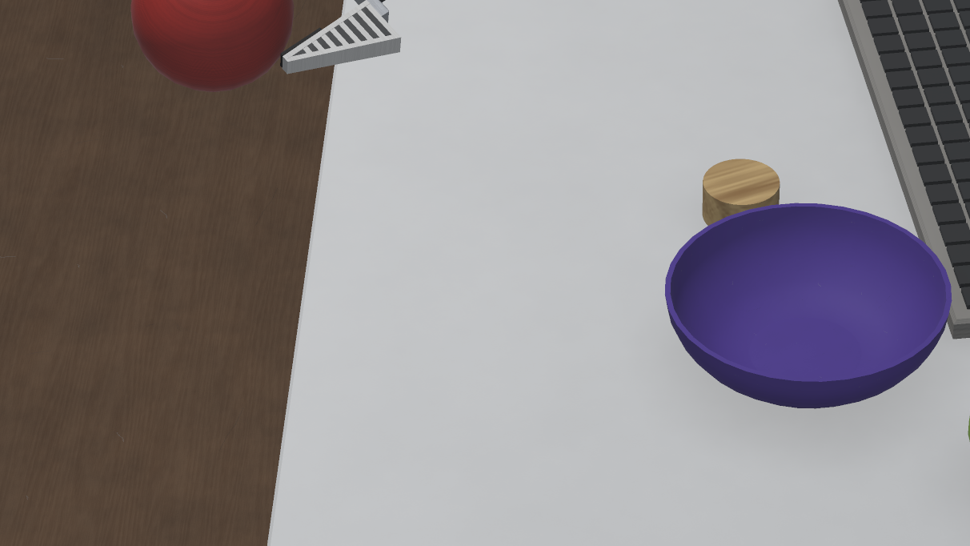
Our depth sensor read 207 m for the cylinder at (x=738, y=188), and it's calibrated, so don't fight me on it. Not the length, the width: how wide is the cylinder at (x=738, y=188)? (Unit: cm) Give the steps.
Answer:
207 m can't be right, so I'll go by the picture.
Distance ~ 207.2 cm
Edges: (702, 197), (777, 174)
Size in the image = sqrt((777 - 702)**2 + (197 - 174)**2) = 78 px
Focal length ~ 3620 px
True size = distance * size in the image / focal length = 207.2 * 78 / 3620 = 4.5 cm
